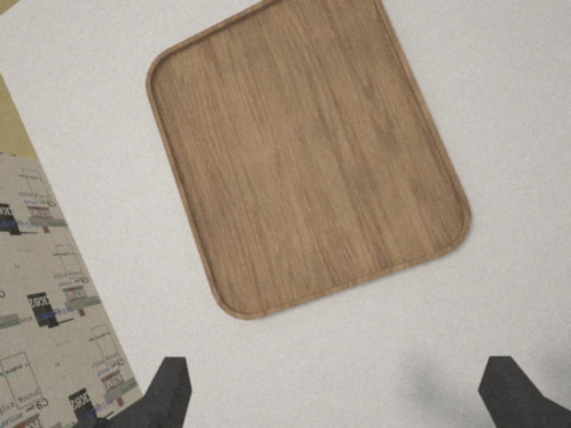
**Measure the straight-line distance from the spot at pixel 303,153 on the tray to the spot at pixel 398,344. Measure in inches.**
approximately 8.2 inches

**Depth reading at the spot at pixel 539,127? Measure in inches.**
approximately 13.2 inches

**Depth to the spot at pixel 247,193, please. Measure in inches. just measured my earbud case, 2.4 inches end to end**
approximately 15.2 inches

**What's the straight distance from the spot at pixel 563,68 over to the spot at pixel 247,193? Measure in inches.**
approximately 12.5 inches

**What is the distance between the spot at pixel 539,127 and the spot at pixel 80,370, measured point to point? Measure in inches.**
approximately 28.9 inches

